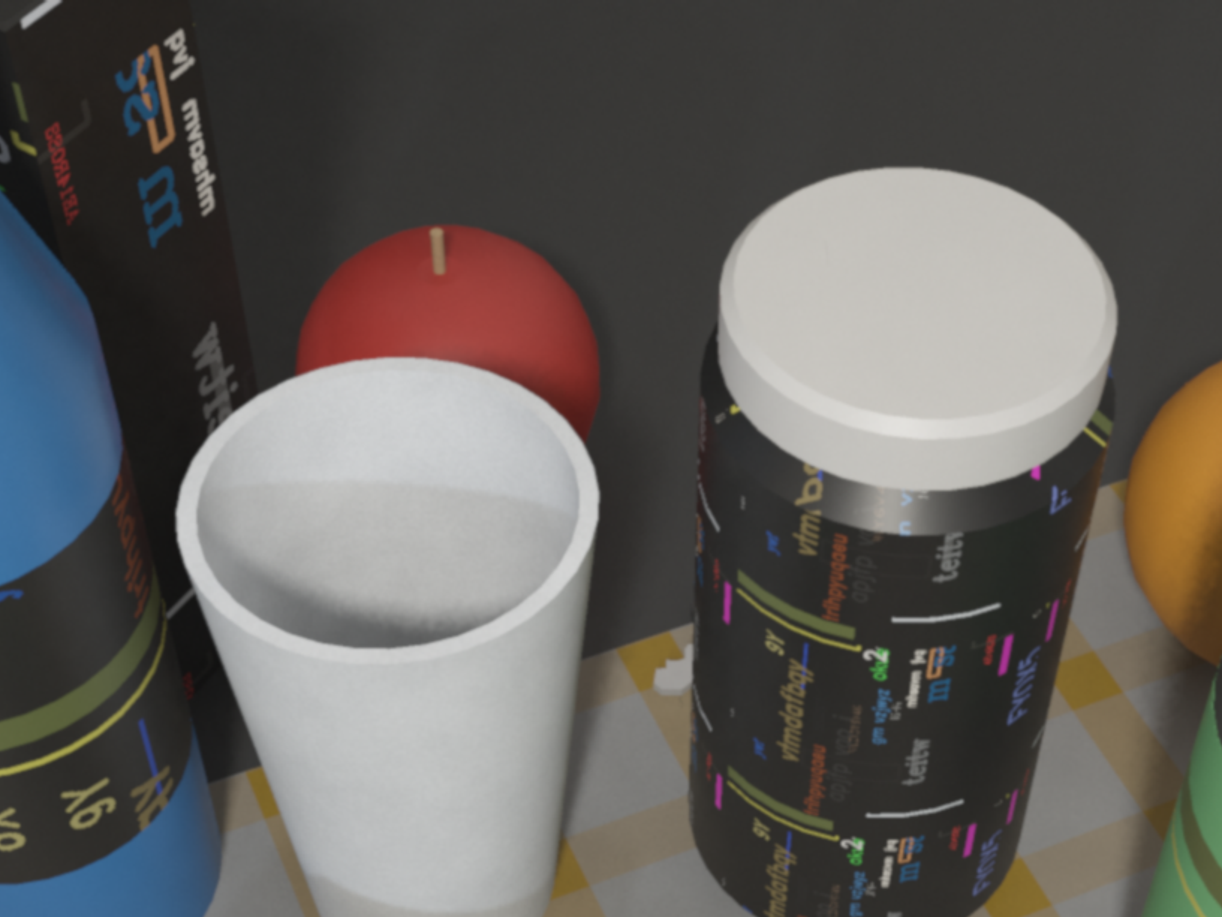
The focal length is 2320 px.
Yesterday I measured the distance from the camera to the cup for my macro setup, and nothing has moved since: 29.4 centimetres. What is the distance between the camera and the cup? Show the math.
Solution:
Distance from the camera = 29.4 cm (your figure)
Answer: 29.4 cm
